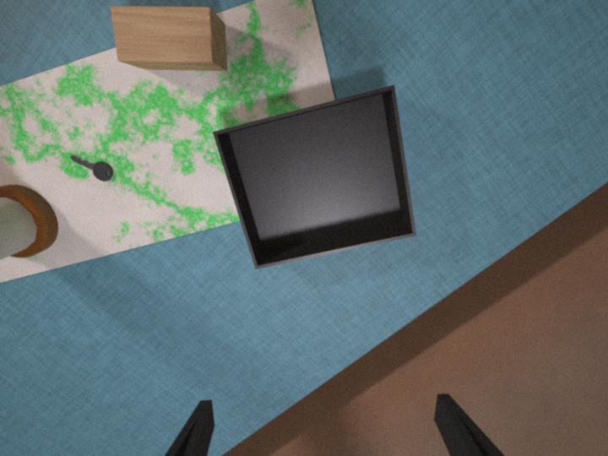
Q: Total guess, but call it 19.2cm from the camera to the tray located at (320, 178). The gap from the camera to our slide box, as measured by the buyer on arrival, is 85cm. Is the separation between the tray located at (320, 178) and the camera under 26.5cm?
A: No
